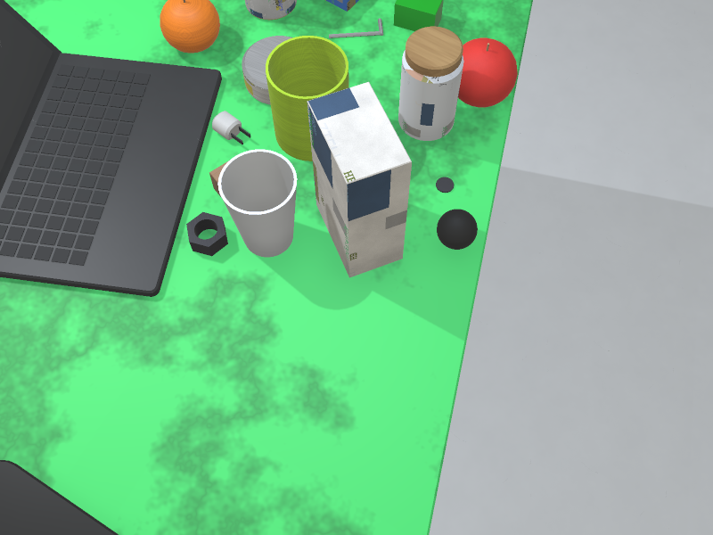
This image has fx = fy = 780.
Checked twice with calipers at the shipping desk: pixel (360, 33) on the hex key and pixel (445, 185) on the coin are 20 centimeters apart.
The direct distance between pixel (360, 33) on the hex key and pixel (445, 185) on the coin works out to 20 centimeters.
